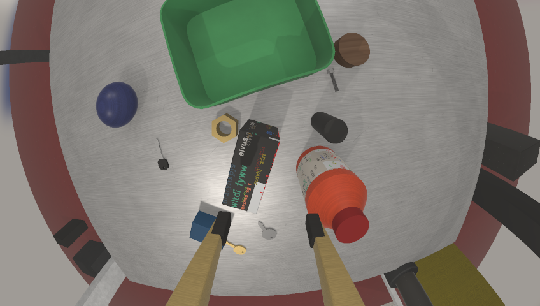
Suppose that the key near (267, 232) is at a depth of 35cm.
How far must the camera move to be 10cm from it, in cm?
25cm
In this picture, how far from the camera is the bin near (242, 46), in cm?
25.3cm
